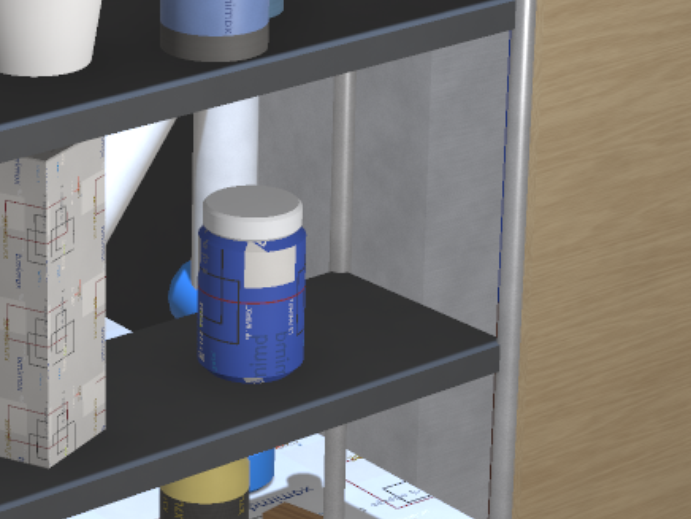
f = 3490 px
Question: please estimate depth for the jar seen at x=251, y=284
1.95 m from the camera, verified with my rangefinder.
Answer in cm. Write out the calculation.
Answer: Depth = 195.0 cm (given)
There's nothing to calculate: the depth is 195.0 cm.
